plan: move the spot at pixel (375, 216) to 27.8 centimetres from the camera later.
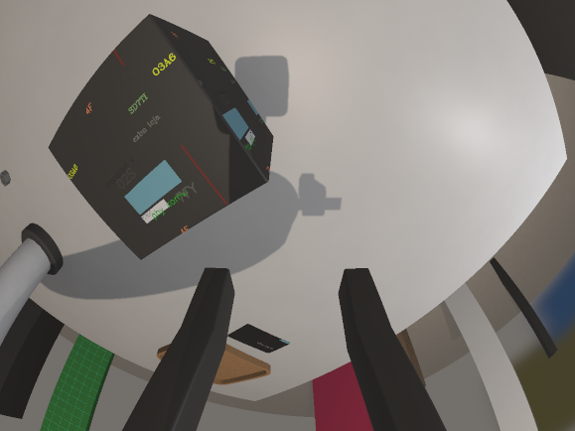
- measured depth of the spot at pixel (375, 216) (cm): 22
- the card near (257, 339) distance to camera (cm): 33.1
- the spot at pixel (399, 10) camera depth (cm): 12.2
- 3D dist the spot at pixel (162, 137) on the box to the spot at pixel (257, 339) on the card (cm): 33
